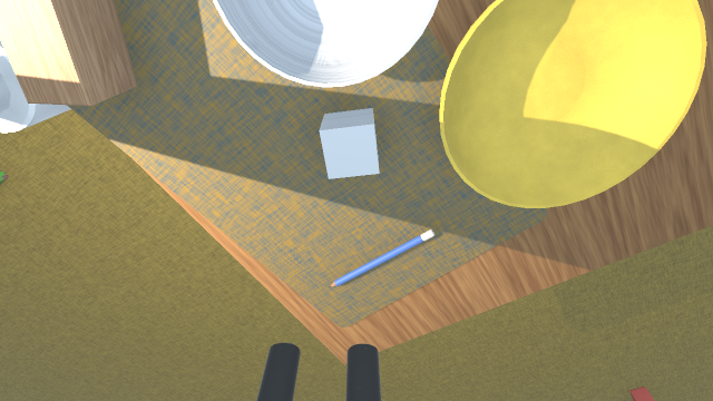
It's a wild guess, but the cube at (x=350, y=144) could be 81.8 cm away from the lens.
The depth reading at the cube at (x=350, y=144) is 29.6 cm.
